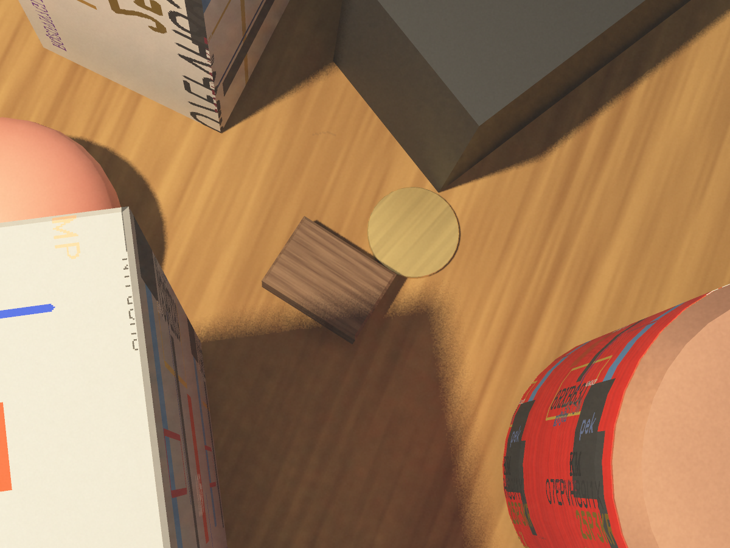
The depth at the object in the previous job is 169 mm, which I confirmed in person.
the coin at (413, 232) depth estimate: 323 mm
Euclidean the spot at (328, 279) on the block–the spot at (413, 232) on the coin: 30 mm
